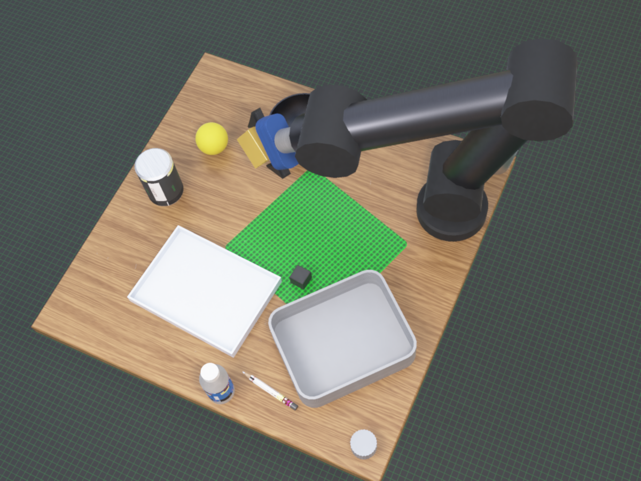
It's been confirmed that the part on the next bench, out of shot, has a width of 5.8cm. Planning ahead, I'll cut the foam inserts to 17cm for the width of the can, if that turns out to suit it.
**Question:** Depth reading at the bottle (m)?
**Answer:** 1.44 meters

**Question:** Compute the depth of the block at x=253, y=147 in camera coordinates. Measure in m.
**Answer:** 1.57 meters

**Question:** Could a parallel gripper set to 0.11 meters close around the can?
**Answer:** Yes

